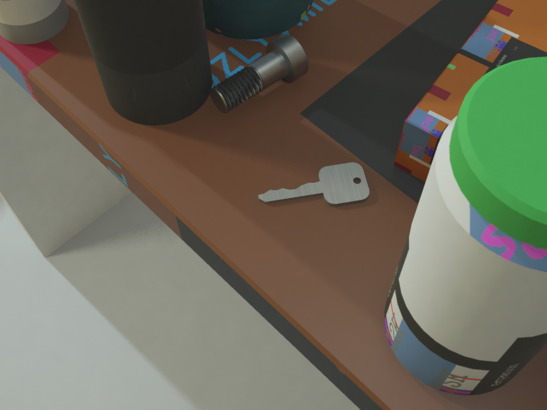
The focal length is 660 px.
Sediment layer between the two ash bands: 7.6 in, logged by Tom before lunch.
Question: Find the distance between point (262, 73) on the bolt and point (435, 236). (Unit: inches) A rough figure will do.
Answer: ~7 in.

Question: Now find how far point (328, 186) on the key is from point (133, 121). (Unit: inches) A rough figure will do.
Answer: ~4 in.

